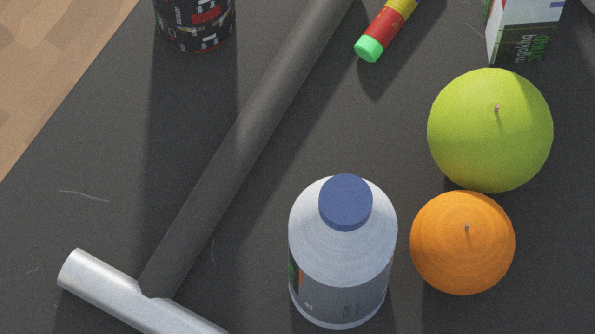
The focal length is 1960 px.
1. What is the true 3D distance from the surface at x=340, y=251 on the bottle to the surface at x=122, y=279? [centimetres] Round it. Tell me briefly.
Around 18 cm.
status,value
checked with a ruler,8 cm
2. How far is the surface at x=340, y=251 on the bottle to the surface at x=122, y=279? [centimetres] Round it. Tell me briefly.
Straight line: 8 cm.
